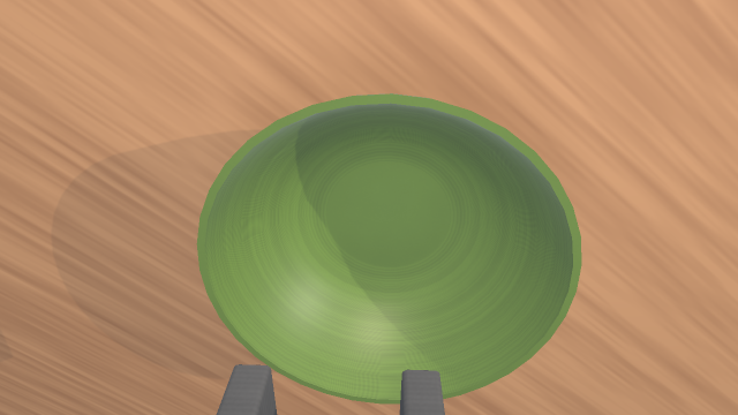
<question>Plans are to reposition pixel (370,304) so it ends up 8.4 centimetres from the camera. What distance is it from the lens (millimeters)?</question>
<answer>237 millimeters</answer>
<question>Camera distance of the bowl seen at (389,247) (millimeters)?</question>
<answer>228 millimeters</answer>
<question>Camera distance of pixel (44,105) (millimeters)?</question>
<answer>208 millimeters</answer>
